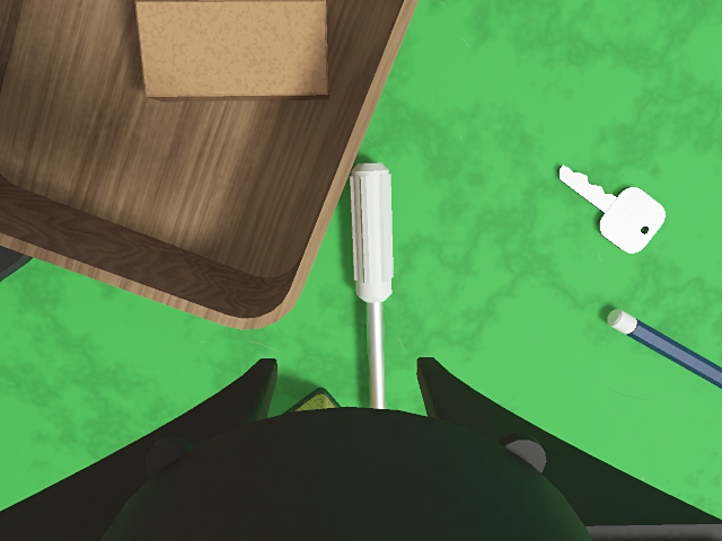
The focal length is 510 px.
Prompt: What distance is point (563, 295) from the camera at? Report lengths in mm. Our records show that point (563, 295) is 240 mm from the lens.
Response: 240 mm

